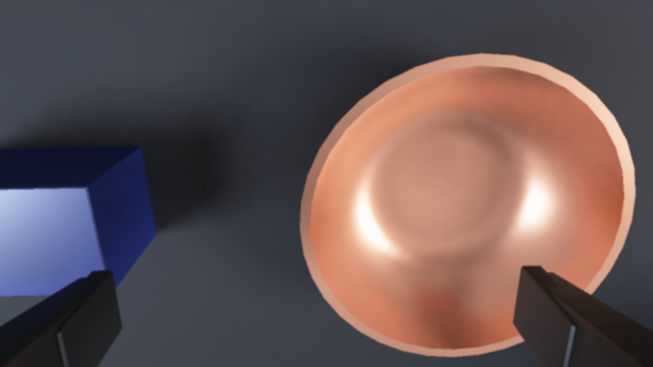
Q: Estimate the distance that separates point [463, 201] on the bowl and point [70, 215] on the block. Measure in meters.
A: 0.122 m
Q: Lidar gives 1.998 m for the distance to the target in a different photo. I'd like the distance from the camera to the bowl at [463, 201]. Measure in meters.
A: Its depth is about 0.158 m.
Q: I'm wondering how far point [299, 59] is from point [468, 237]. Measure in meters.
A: About 0.086 m.
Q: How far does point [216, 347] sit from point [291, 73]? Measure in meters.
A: I get 0.114 m.
